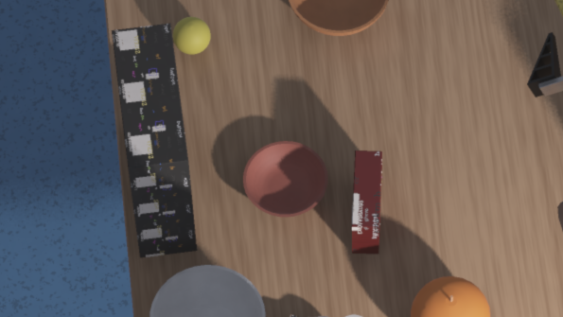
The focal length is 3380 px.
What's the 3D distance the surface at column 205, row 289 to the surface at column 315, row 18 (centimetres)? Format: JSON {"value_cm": 34}
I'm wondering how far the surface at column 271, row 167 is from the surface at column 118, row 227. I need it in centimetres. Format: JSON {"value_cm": 99}
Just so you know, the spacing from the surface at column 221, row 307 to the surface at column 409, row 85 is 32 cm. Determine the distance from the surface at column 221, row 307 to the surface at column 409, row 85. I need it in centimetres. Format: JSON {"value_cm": 32}
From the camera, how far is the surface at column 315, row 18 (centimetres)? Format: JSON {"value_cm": 357}
